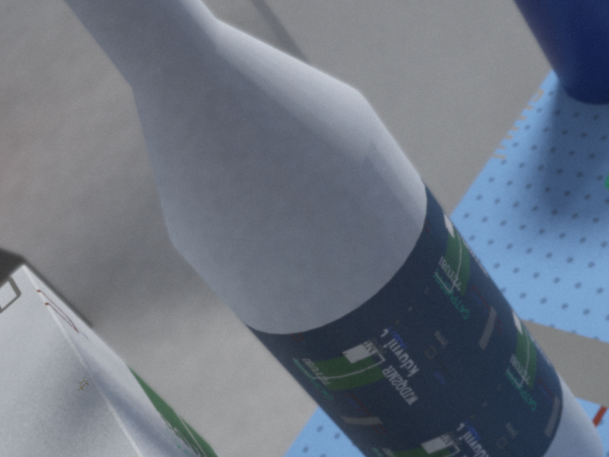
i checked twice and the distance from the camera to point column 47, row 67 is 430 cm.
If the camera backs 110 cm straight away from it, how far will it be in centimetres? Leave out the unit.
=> 540
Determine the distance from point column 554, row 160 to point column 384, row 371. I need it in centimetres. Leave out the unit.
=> 32
